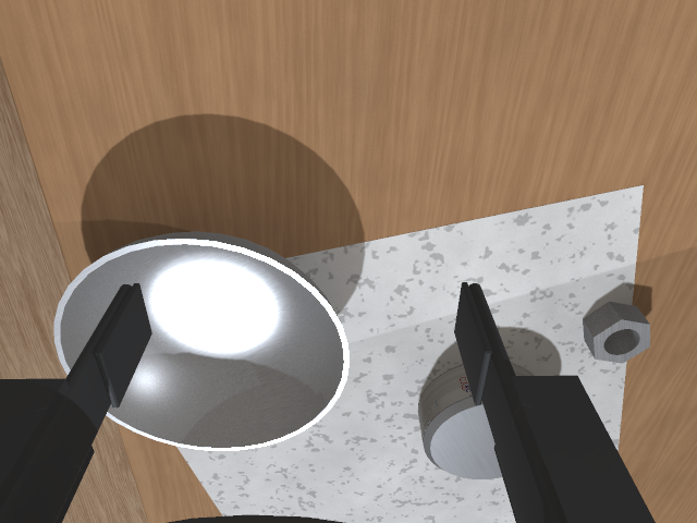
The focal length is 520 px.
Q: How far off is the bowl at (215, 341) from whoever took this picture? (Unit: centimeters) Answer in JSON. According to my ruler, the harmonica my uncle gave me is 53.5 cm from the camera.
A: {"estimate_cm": 32.2}
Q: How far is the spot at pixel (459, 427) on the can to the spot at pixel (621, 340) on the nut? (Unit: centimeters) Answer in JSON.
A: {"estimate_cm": 11.3}
